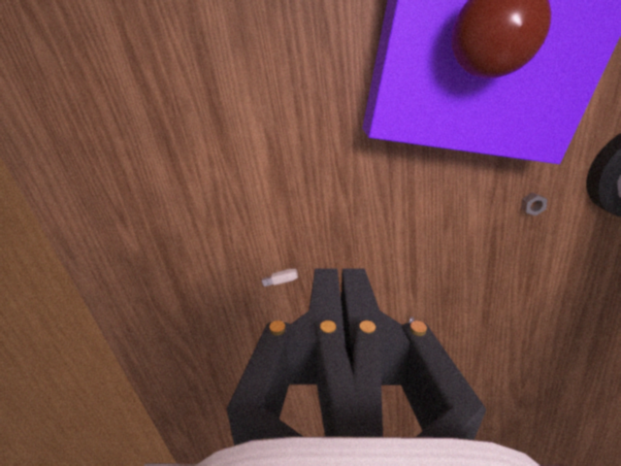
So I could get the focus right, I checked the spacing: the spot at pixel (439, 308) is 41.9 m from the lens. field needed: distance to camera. About 41.9 centimeters, going by the photo. Is 41.9 m a typo?
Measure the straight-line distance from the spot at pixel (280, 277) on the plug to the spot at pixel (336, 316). around 27.9 centimeters
